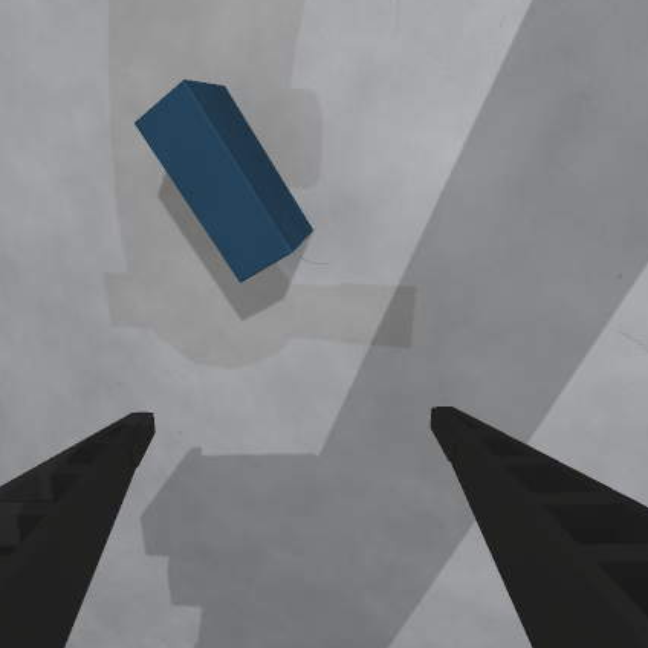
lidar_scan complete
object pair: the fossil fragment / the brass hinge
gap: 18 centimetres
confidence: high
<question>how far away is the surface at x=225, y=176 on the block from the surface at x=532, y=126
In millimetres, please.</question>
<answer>114</answer>
